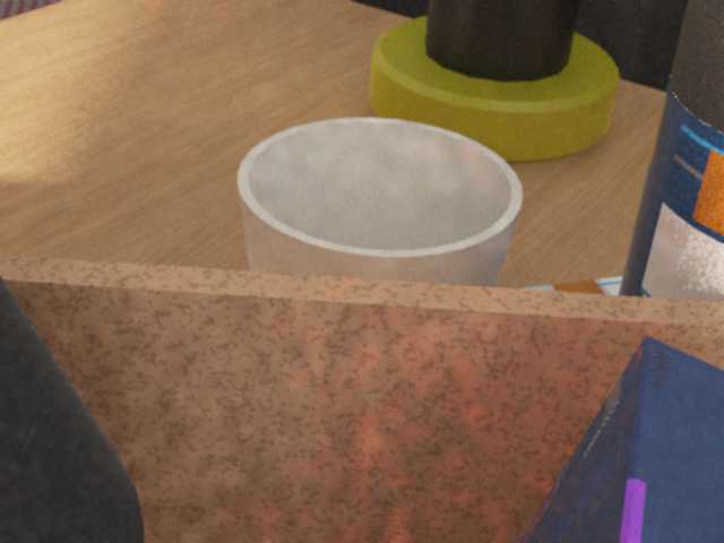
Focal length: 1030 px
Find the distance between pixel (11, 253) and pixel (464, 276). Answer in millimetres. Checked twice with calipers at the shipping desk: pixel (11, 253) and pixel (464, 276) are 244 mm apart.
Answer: 244 mm
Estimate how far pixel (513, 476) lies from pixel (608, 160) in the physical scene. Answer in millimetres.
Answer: 334 mm
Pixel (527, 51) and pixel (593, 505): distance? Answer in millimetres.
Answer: 395 mm
